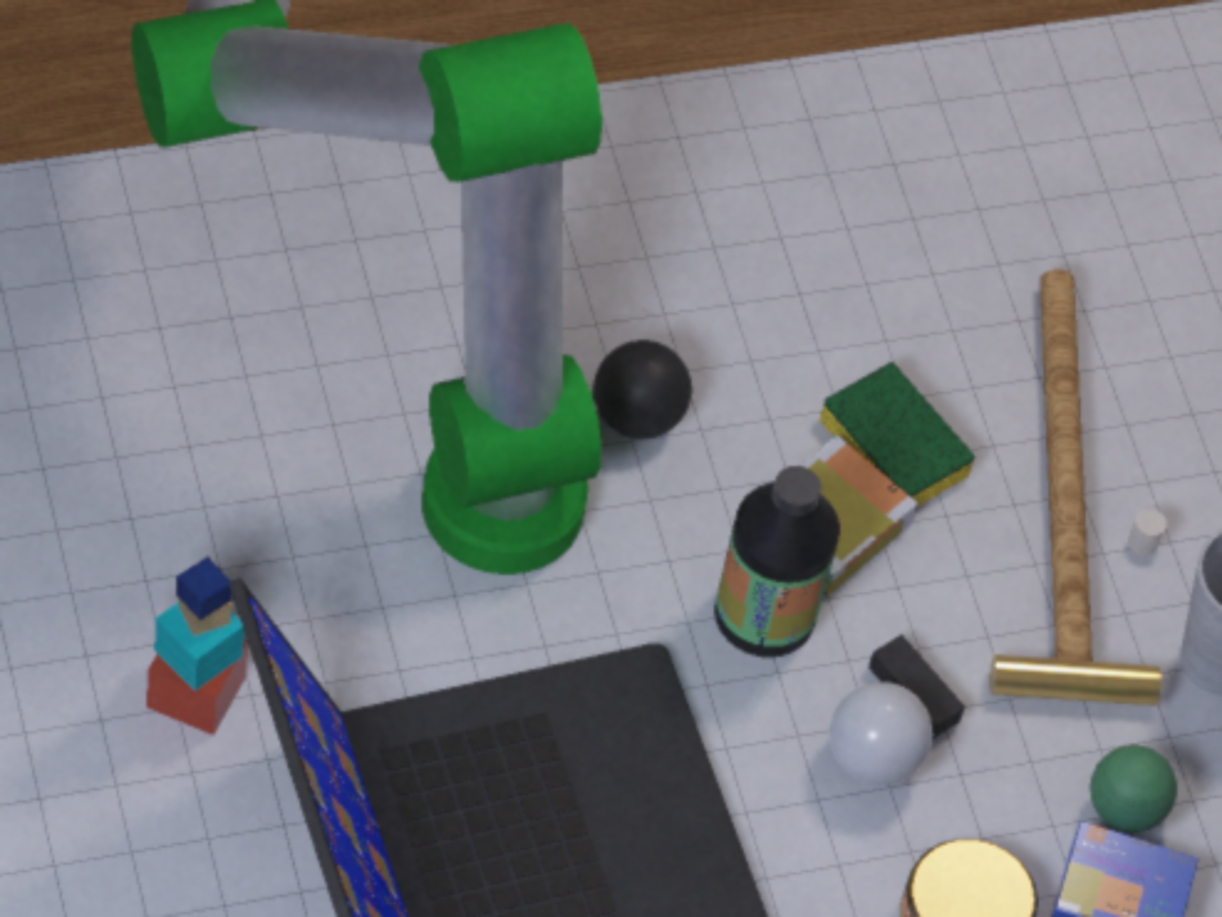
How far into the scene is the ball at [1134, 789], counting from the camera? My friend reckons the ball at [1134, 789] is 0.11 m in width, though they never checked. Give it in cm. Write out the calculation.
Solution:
Physical size ≈ 5.4 cm
Edges: (1091, 789), (1176, 789)
Size in the image = 1176 - 1091 = 85 px
Focal length ≈ 4590 px
Distance = focal length × physical size / size in the image = 4590 × 5.4 / 85 = 291.6 cm
